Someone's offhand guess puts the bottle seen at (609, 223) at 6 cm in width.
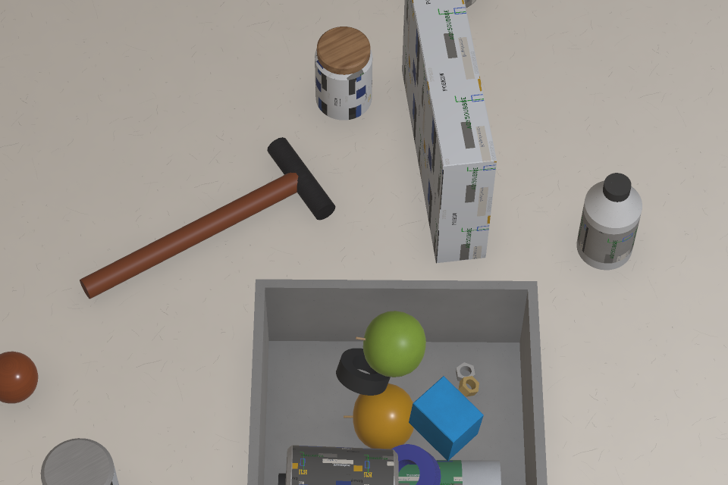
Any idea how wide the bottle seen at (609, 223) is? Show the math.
Distance from the camera ≈ 213.4 cm
Edge pixels: (581, 215), (637, 226)
Size in the image = √((637 - 581)² + (226 - 215)²) = 57 px
Focal length ≈ 1920 px
Actual size = distance from the camera × size in the image / focal length = 213.4 × 57 / 1920 = 6.3 cm
